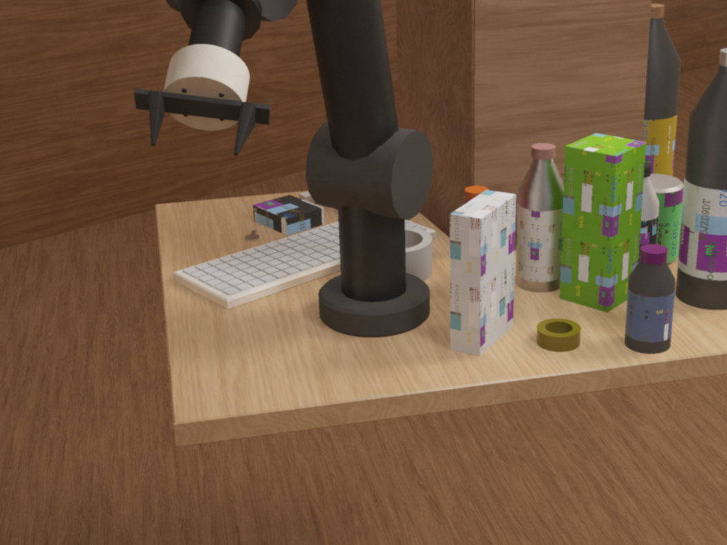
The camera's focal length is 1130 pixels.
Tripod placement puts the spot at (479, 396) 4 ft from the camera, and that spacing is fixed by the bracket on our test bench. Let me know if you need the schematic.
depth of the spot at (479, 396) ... 4 ft.
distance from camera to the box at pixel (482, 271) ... 4.1 ft.
